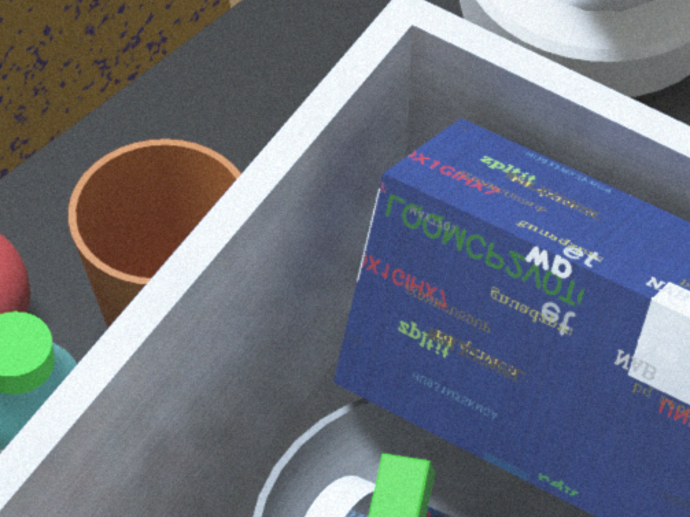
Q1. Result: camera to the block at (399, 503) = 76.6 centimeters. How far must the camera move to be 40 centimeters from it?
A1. That would be 36.6 centimeters.

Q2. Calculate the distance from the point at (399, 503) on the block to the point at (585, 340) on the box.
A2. Straight line: 8.1 centimeters.

